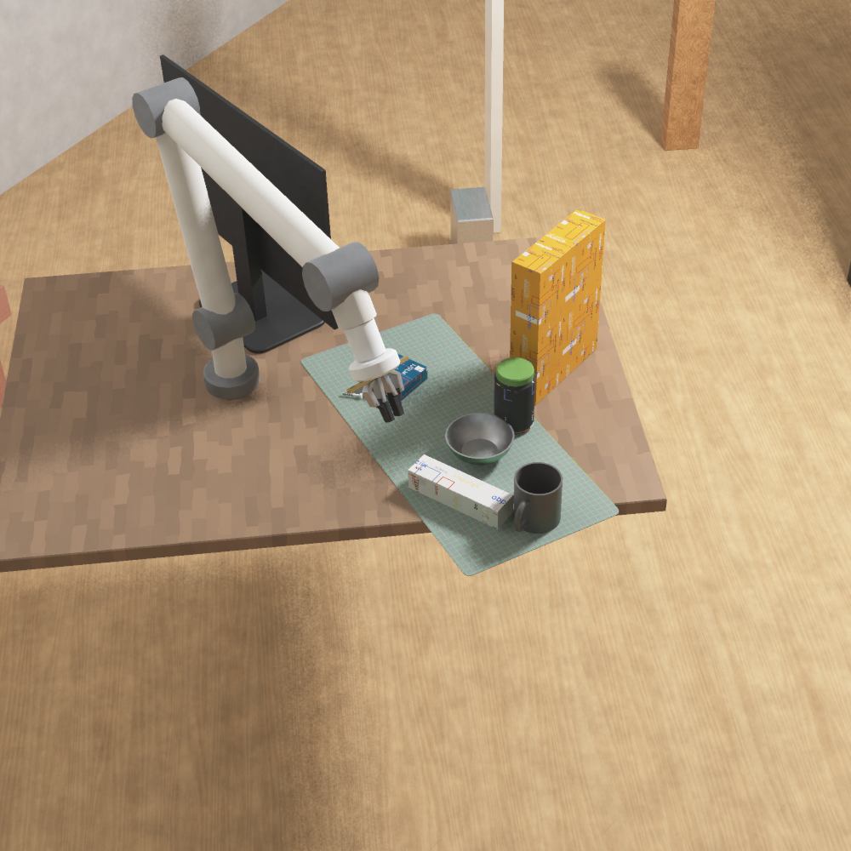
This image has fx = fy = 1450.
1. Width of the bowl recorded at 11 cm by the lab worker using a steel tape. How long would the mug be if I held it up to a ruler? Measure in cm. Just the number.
11
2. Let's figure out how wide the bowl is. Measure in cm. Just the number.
11
